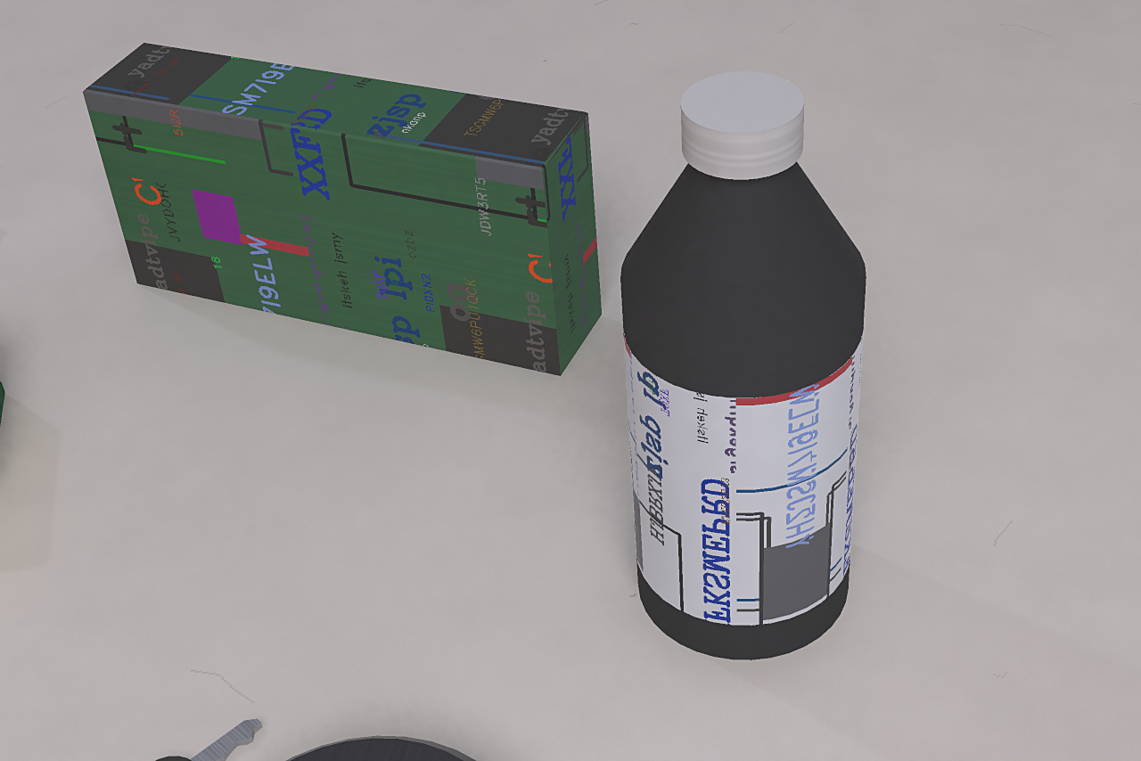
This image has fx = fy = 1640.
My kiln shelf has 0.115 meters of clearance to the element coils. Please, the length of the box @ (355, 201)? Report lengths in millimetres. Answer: ~189 millimetres
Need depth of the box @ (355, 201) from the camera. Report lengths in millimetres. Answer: ~577 millimetres
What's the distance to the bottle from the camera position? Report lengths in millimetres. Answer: ~415 millimetres
